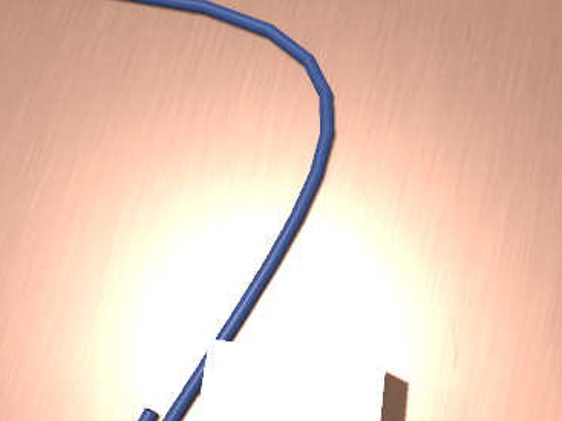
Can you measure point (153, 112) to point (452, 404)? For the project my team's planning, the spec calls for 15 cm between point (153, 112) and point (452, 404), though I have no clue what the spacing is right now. 12.5 cm
